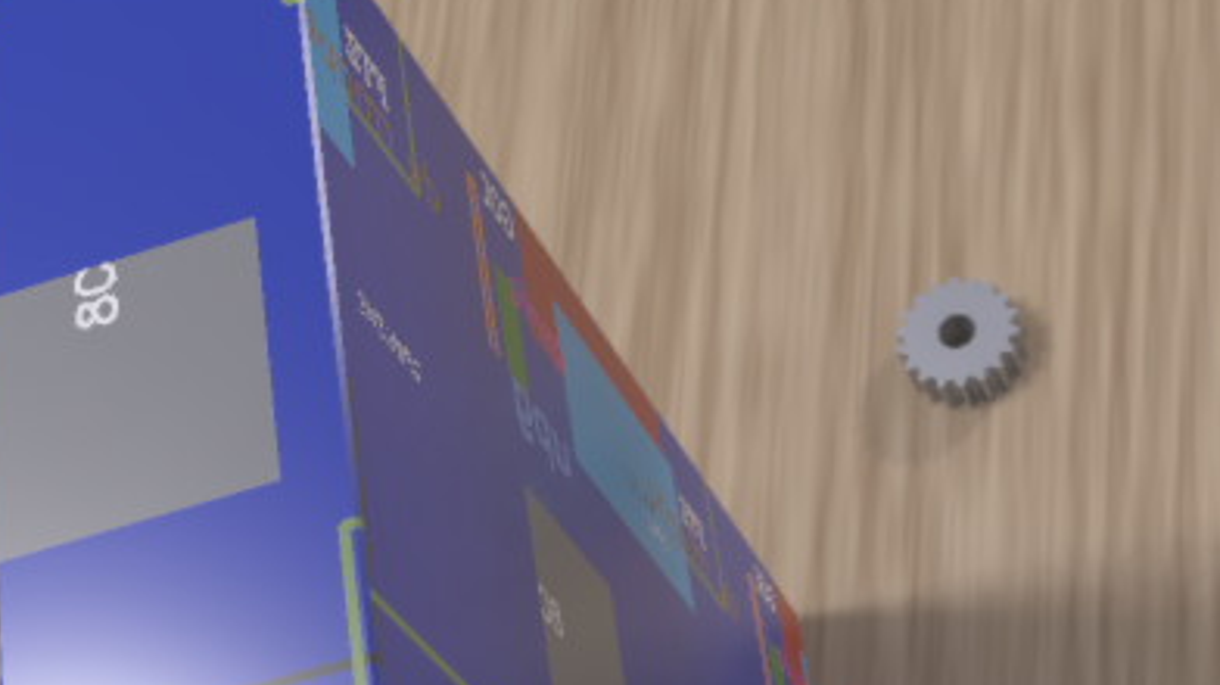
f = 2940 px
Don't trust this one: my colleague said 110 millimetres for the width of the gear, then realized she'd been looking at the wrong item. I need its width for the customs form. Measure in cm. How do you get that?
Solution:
Depth ≈ 70.3 cm
Edges: (906, 371), (1018, 315)
Apparent size = √((1018 - 906)² + (371 - 315)²) = 125 px
True size = depth × apparent size / focal length = 70.3 × 125 / 2940 = 3.0 cm
